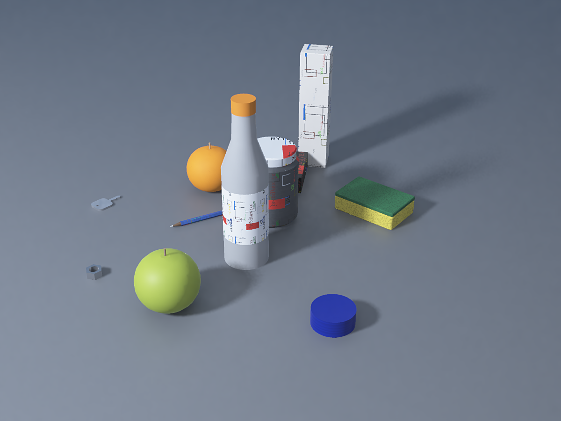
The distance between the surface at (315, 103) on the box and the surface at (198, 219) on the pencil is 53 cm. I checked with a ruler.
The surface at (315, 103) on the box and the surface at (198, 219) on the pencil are 53 cm apart.
